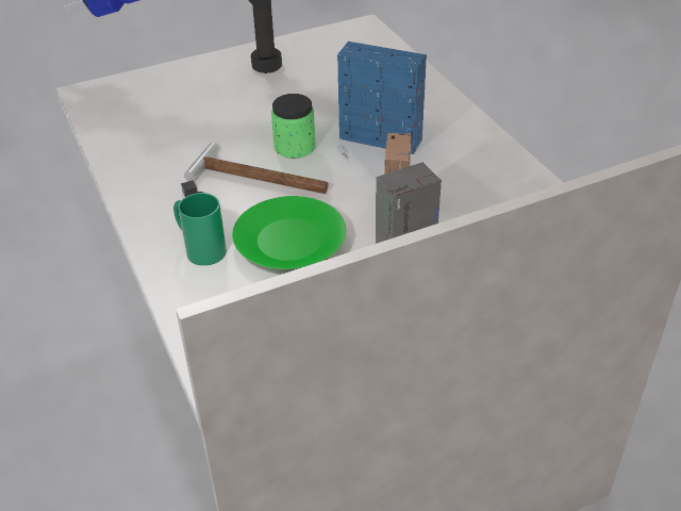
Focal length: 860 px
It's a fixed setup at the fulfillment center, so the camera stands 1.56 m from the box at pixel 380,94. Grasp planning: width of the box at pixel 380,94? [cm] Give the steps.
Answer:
Distance from the camera = 156.0 cm, as given
Opposite edges: (338, 95), (423, 100)
Size in the image = sqrt((423 - 338)^2 + (100 - 95)^2) = 85 px
True size = distance from the camera * size in the image / focal length = 156.0 * 85 / 860 = 15.4 cm
